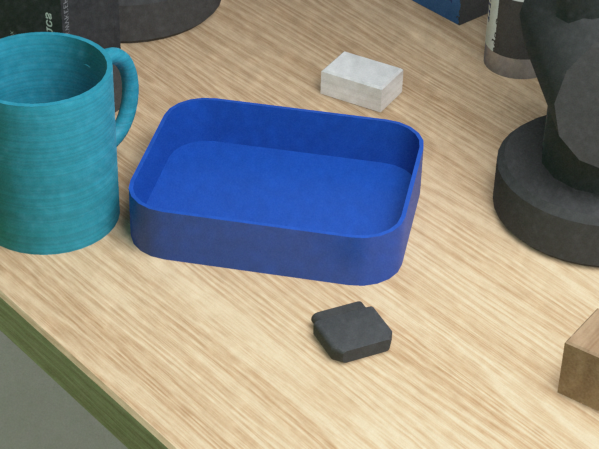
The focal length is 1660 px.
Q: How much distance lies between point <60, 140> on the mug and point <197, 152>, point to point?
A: Just about 14.1cm.
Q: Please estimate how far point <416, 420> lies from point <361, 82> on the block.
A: Roughly 29.9cm in a straight line.
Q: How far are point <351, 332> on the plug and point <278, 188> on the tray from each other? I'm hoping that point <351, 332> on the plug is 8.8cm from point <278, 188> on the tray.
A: Roughly 14.8cm.
